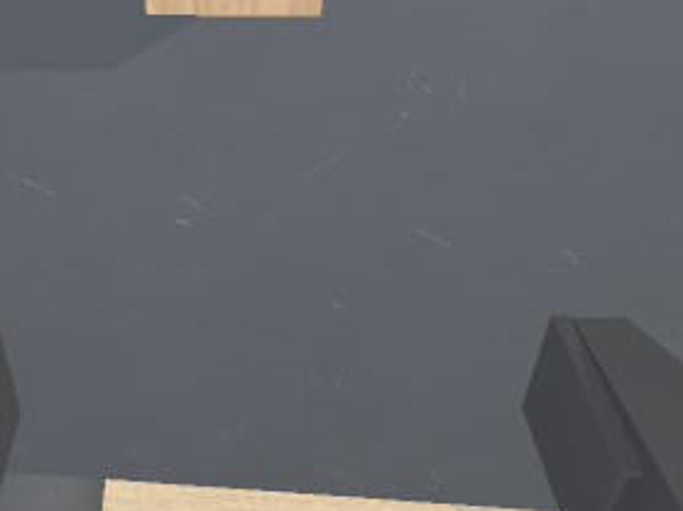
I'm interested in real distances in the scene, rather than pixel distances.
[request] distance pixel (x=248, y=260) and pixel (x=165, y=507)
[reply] Approximately 164.8 cm
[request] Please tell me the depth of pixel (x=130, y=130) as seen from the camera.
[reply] Approximately 30.7 cm
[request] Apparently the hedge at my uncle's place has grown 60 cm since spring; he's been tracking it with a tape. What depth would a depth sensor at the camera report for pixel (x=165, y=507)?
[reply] Approximately 186.1 cm
